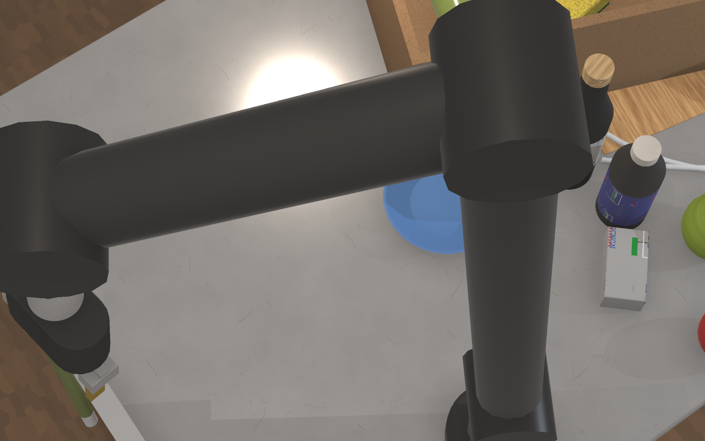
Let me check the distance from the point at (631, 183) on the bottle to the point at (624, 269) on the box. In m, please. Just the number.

0.104

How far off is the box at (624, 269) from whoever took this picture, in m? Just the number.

1.506

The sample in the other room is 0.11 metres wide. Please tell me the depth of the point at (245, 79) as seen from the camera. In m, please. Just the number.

1.636

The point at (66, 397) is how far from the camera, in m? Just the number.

2.443

